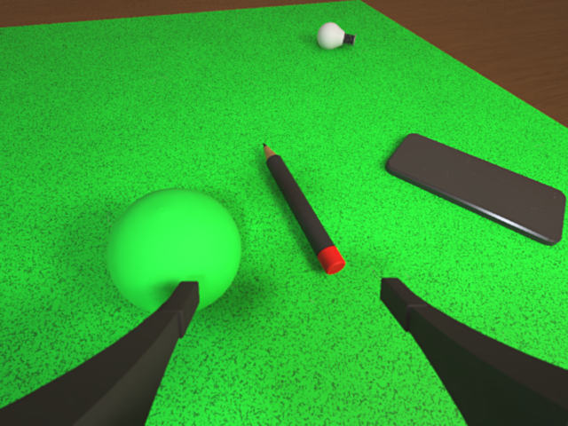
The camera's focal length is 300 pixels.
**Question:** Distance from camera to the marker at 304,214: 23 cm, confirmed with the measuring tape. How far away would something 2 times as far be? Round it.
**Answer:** 46 cm.

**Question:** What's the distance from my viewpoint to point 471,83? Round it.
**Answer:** 41 cm.

